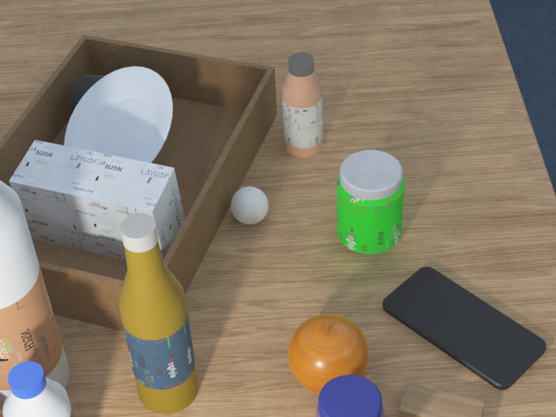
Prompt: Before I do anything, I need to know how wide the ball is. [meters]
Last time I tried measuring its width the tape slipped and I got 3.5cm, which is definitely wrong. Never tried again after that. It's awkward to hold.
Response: I'd put it at 0.041 metres.

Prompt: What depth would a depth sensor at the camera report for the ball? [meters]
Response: The ball sits about 1.174 metres away.

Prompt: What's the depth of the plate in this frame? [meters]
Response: The depth is 1.243 metres.

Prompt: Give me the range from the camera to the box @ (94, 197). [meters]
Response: Looks like 1.097 metres.

